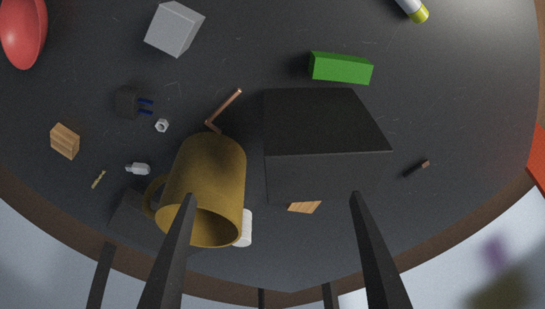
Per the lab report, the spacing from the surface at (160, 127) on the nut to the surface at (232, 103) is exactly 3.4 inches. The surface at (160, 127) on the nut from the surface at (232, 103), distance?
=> 3.4 inches
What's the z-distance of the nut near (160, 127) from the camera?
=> about 8.6 inches
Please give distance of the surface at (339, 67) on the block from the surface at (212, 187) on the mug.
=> about 5.7 inches
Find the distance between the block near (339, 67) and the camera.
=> about 6.5 inches
